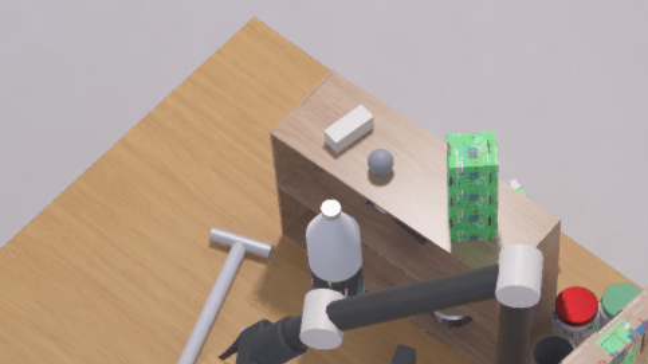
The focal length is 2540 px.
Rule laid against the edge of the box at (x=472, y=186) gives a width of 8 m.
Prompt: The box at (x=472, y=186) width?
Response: About 8 cm, going by the photo. Is 8 m a typo?

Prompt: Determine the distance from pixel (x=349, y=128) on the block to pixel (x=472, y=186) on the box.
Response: Approximately 31 cm

